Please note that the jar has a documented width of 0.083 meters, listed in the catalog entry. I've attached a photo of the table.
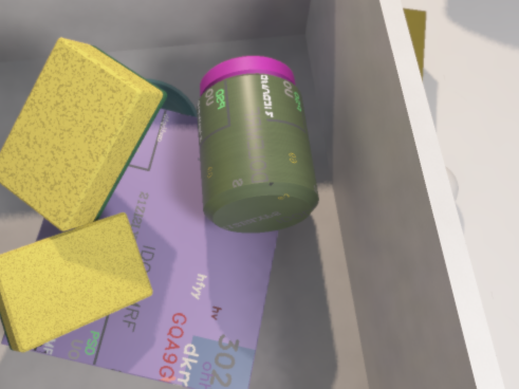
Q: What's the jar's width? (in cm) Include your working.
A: True size: about 8.3 cm (given)
So the width is 8.3 cm.
